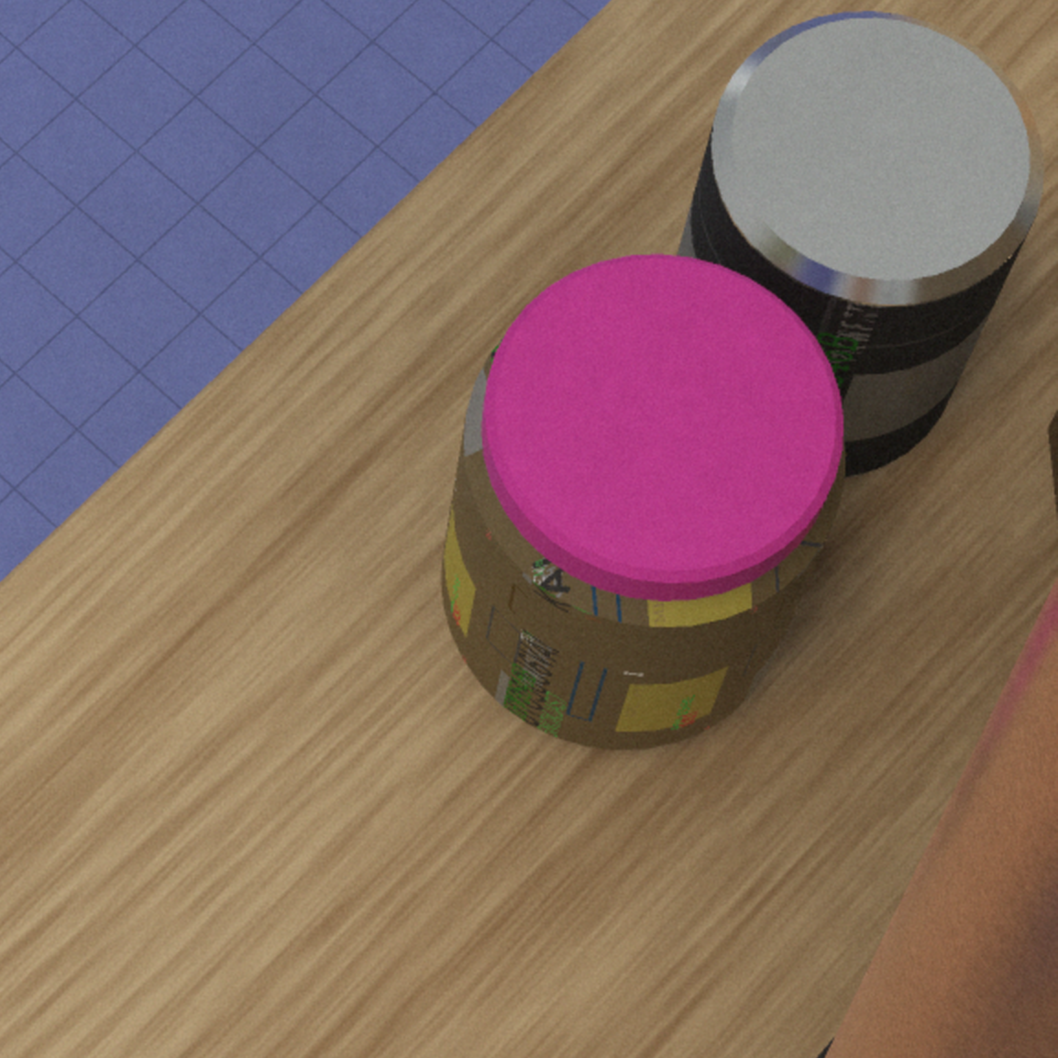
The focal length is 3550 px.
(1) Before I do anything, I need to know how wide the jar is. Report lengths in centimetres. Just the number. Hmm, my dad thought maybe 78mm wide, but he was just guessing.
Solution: 8.1
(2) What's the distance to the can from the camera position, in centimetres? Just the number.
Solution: 78.5
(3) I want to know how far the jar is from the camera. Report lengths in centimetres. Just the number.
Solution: 75.4
